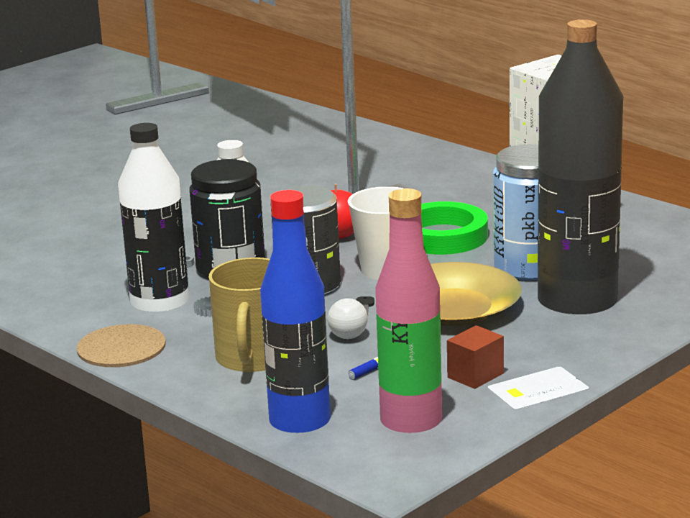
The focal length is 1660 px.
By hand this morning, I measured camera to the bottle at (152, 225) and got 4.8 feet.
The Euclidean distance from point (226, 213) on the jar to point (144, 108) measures 1.8 feet.
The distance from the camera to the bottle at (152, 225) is 4.8 feet.
